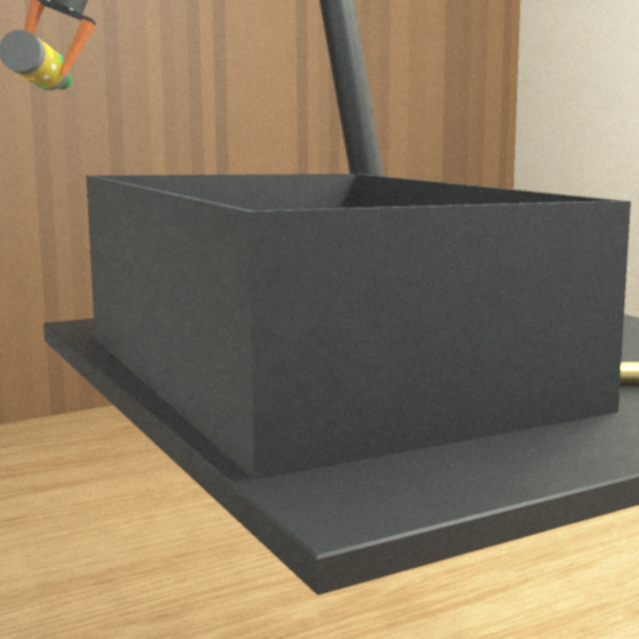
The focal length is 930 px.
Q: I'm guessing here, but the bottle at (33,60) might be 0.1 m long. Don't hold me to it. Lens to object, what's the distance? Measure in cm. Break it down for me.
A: True size ≈ 11.6 cm
Endpoints: (2, 38), (70, 84)
Size in the image = √((70 − 2)² + (84 − 38)²) = 82 px
Distance = focal length × true size / size in the image = 930 × 11.6 / 82 = 131.6 cm
